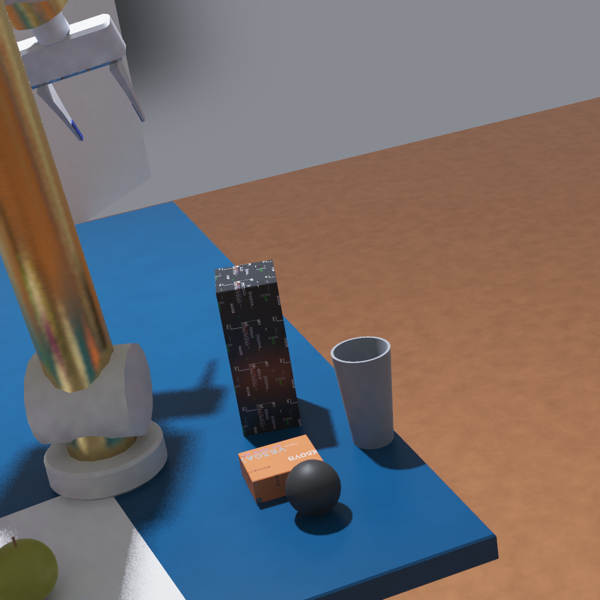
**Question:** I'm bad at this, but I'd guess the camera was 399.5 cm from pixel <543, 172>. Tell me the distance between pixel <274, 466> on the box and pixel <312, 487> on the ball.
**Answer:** Approximately 8.9 cm.

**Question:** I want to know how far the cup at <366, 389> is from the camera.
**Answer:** Approximately 118.9 cm.

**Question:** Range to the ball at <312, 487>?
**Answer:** Approximately 108.9 cm.

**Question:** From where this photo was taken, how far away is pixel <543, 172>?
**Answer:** Approximately 520.1 cm.

